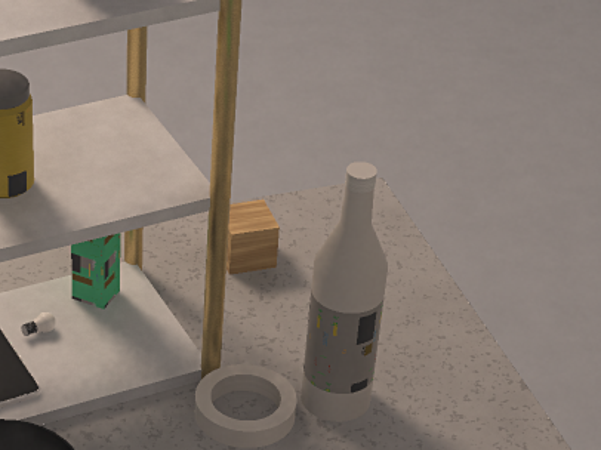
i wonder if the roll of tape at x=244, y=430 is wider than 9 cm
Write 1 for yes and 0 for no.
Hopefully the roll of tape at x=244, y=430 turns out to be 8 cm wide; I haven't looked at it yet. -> 1
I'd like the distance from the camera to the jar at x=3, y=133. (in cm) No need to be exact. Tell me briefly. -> Maybe 176 cm.
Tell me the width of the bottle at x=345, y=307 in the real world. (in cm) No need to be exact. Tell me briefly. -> 8 cm or so.
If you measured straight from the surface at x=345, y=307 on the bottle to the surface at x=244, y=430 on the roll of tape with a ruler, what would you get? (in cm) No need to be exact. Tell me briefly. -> Just about 17 cm.
